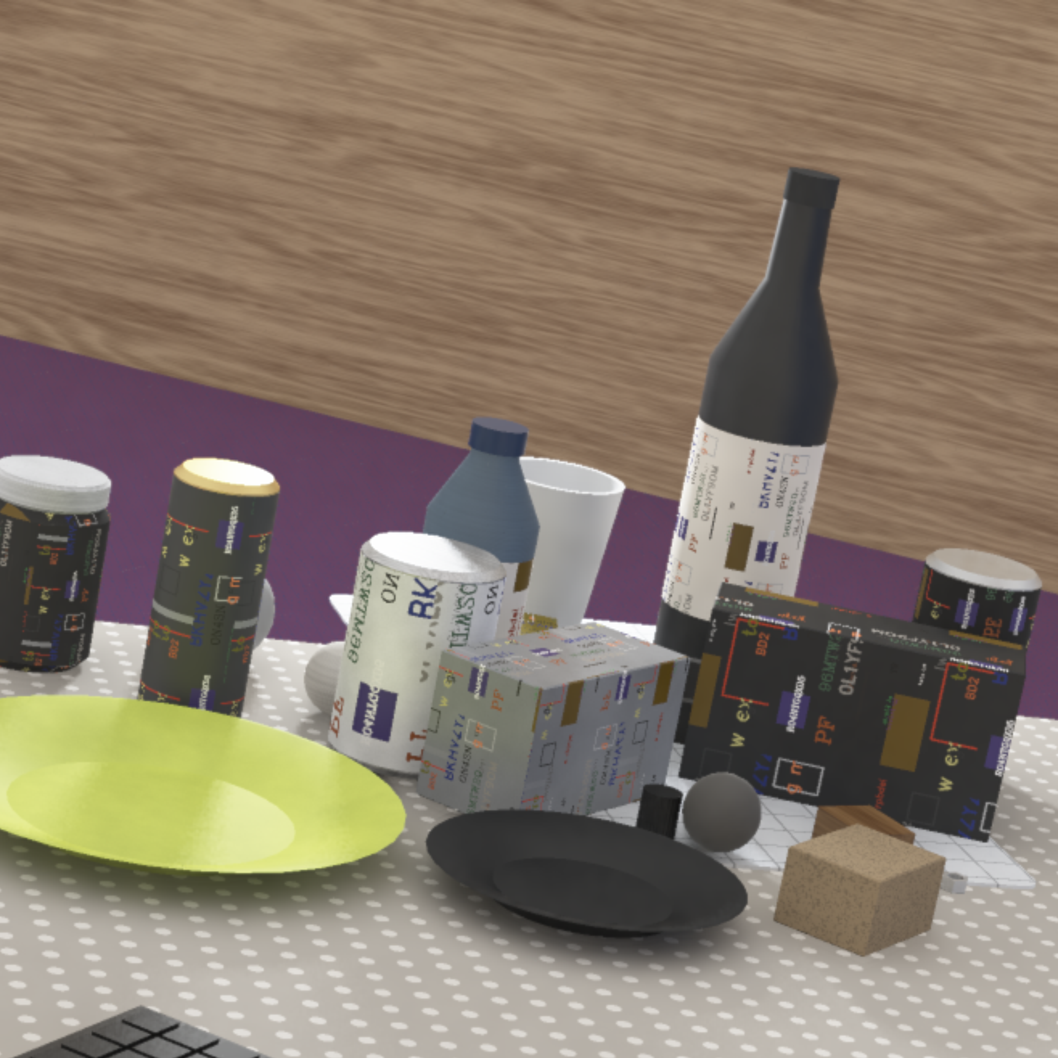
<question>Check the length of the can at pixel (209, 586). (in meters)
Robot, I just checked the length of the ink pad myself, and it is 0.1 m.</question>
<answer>0.12 m.</answer>
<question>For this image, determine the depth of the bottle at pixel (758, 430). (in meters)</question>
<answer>1.97 m, roughly.</answer>
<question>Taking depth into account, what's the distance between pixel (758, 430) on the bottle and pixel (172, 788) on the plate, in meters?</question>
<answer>Close to 0.46 m.</answer>
